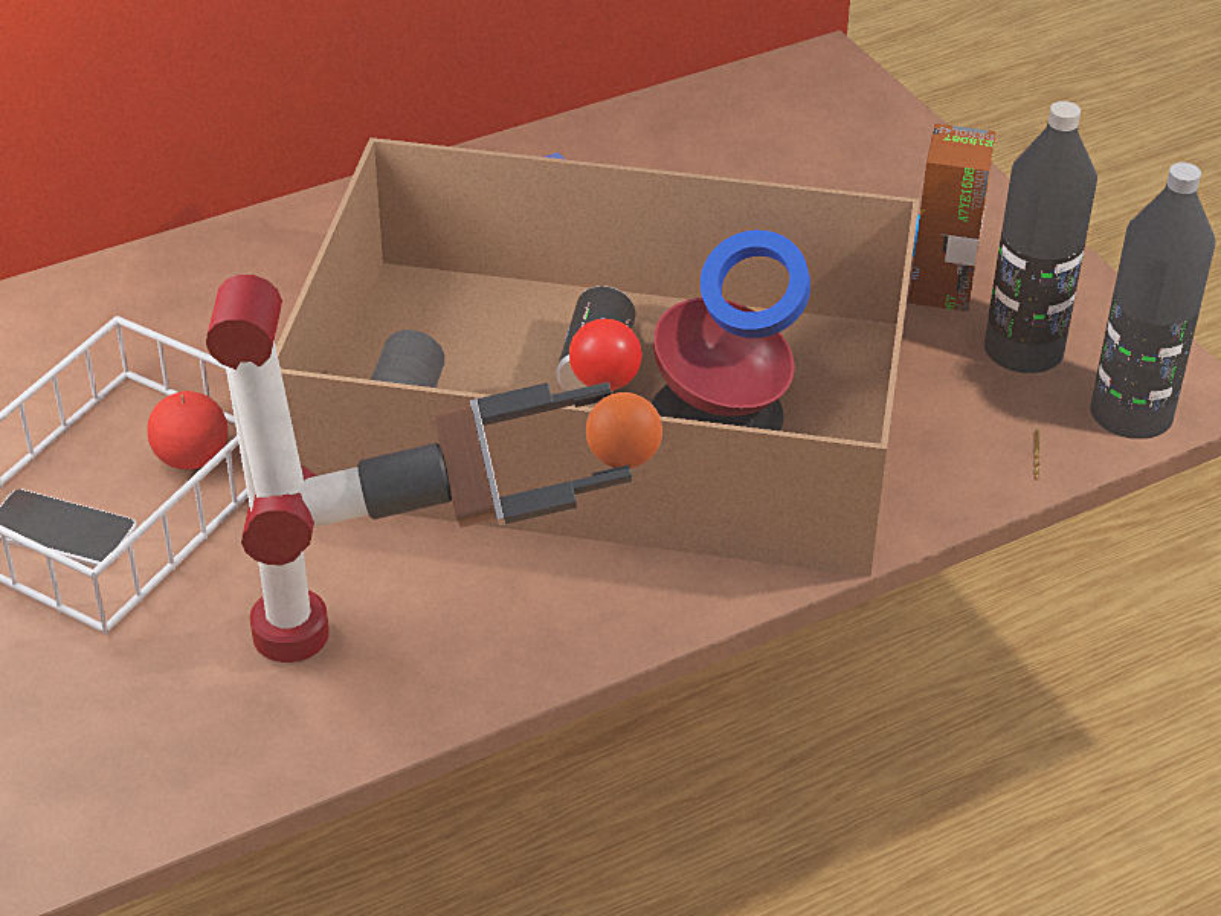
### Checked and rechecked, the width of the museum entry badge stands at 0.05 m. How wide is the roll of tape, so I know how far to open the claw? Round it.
Roughly 0.1 m.

